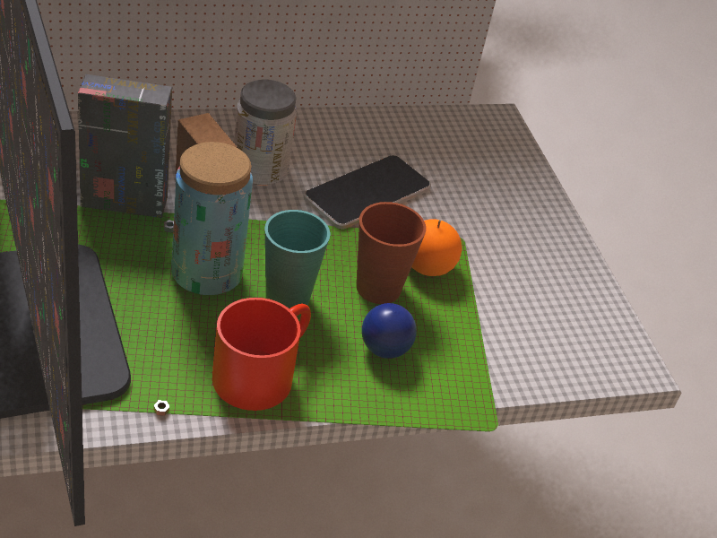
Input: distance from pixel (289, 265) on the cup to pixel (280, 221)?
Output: About 57 millimeters.
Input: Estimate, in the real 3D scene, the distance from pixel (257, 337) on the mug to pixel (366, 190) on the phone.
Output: About 300 millimeters.
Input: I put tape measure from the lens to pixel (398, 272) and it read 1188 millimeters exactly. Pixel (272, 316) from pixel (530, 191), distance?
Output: About 459 millimeters.
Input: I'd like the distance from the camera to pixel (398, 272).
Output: 1188 millimeters.
